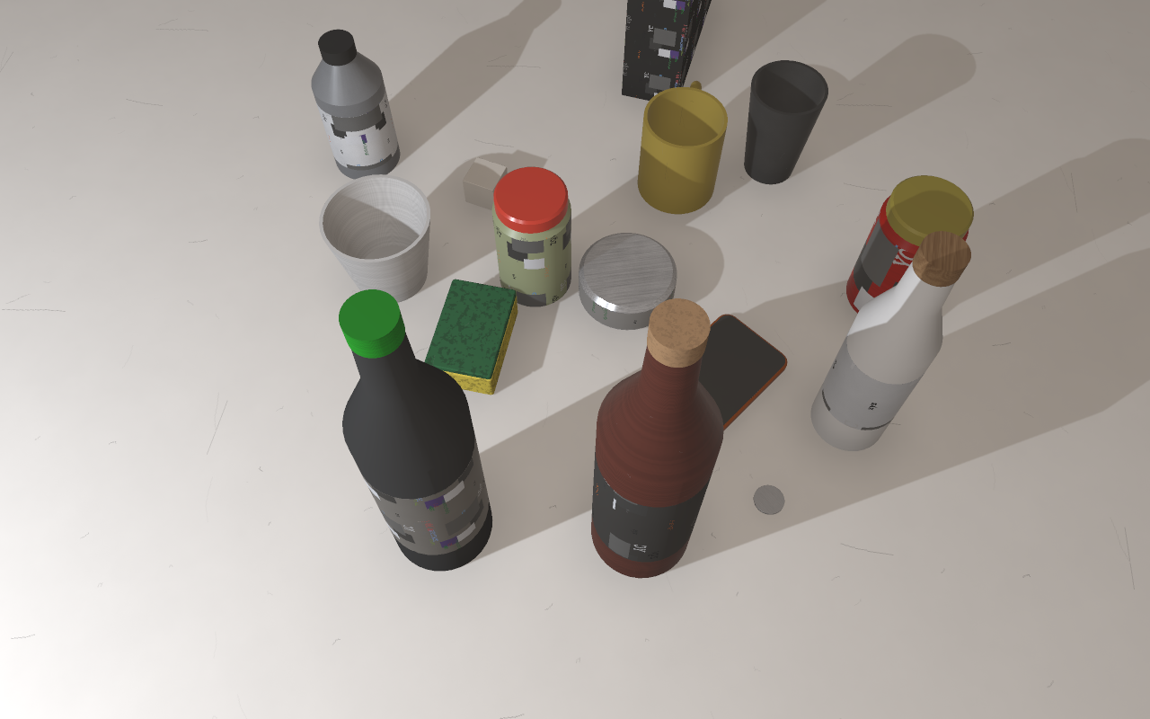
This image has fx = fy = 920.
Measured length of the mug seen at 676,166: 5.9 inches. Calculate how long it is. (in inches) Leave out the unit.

5.9

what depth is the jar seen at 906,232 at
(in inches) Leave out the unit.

36.8

